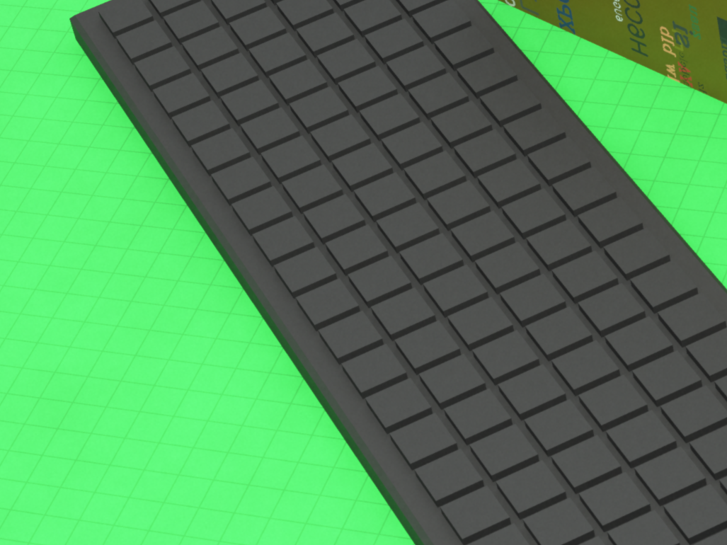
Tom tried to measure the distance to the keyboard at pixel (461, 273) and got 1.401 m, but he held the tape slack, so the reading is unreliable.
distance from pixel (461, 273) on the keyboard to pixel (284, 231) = 0.068 m
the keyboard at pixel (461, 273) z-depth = 1.092 m
